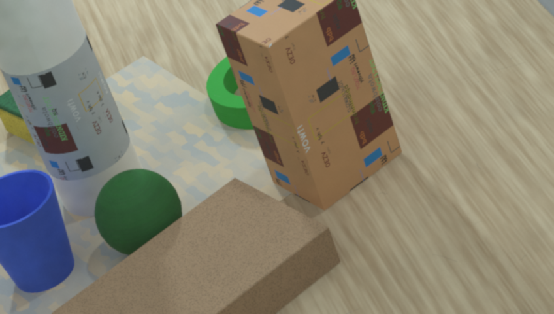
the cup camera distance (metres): 1.32
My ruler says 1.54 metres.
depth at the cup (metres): 1.54
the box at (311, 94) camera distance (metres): 1.5
